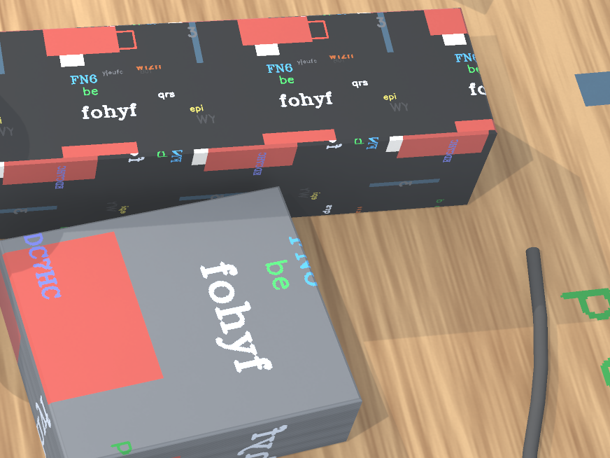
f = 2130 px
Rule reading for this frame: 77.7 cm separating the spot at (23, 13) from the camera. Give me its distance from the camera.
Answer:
77.7 cm
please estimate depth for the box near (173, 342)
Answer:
67.9 cm
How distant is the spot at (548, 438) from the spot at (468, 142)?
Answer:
10.4 cm
